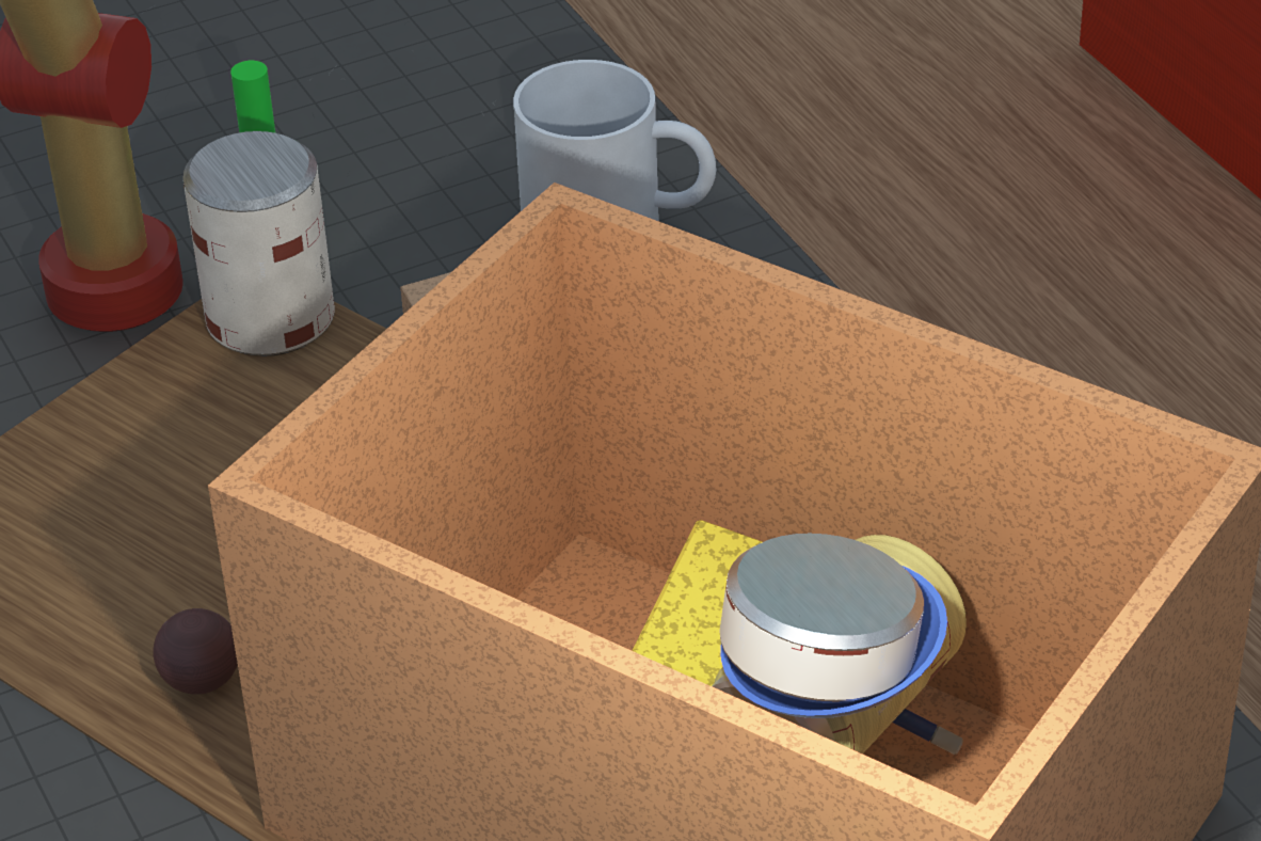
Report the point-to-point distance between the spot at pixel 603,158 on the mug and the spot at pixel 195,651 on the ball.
0.41 metres
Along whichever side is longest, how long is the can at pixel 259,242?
0.13 metres
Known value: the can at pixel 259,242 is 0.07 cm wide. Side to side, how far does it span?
I think there's been a mix-up: it looks like 0.07 metres, not 0.07 cm.
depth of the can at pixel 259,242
1.6 metres
